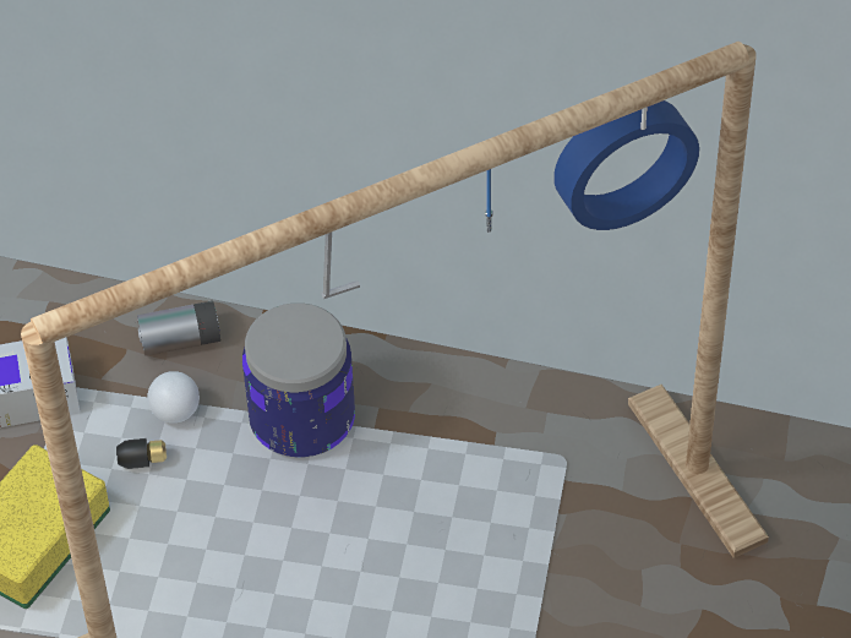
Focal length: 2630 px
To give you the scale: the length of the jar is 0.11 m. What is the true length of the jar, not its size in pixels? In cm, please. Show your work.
Physical span: about 11.0 cm (as stated)
No estimate is needed, so the answer is 11.0 cm.
